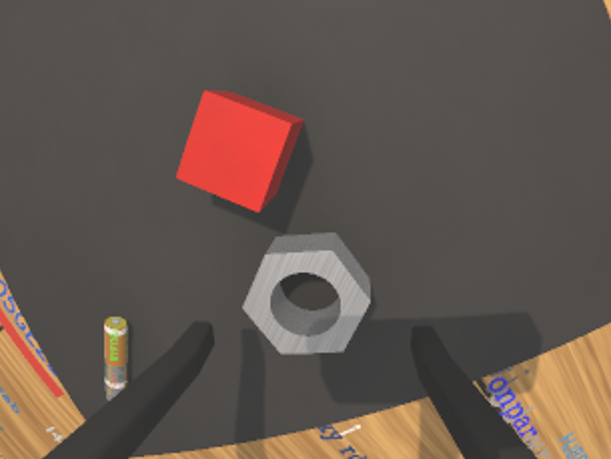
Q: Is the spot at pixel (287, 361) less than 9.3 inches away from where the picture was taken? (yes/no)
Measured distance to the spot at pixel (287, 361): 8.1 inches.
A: Yes
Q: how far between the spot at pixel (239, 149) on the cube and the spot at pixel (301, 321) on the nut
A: 3.1 inches
